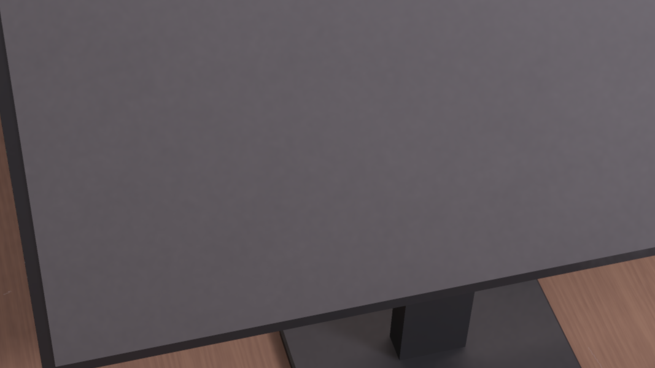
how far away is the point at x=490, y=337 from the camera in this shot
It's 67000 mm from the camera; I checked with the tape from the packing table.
That 67000 mm doesn't fit this picture. I'd estimate 1190 mm.

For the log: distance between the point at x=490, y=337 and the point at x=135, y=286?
323 mm

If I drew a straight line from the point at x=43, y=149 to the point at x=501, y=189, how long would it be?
327 mm

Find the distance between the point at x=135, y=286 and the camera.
1003 mm

